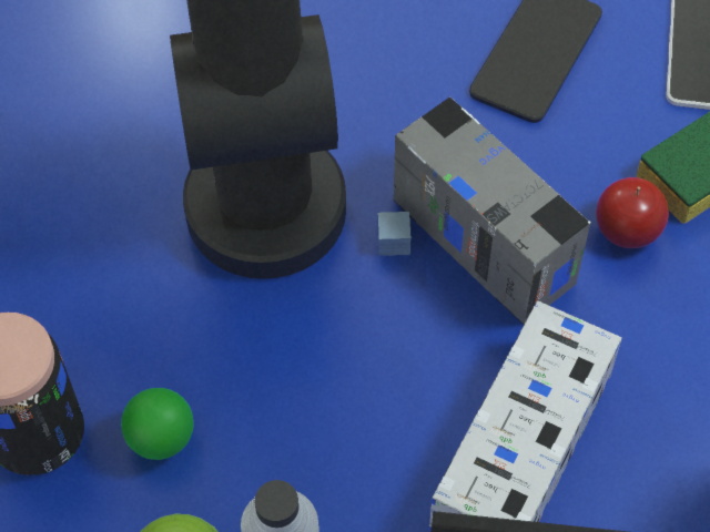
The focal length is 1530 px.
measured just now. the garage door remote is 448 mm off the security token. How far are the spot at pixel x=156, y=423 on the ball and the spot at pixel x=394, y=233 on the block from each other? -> The direct distance between the spot at pixel x=156, y=423 on the ball and the spot at pixel x=394, y=233 on the block works out to 267 mm.
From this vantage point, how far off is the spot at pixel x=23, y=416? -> Along the camera's viewing axis, the spot at pixel x=23, y=416 is 1122 mm out.
